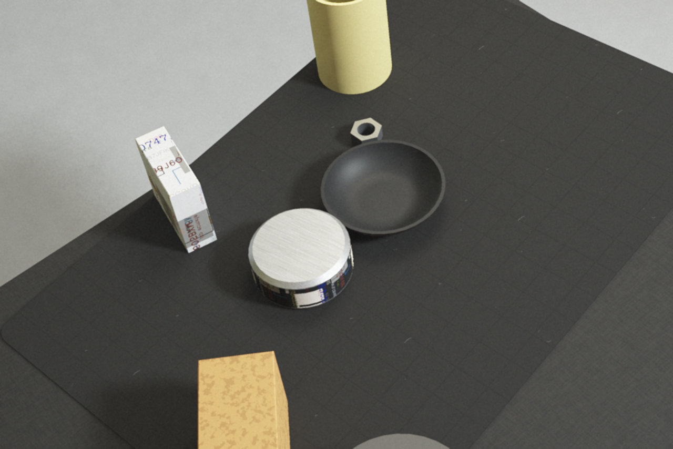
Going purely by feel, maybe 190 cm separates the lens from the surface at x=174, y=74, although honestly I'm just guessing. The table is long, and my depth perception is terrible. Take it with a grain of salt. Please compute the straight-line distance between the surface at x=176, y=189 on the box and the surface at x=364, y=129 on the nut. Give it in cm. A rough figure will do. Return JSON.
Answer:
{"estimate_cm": 21}
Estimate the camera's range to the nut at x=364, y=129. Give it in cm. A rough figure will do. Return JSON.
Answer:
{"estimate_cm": 105}
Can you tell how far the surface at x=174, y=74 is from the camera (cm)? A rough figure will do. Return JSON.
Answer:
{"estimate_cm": 220}
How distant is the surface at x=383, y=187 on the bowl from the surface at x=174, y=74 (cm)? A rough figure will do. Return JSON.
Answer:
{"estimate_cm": 128}
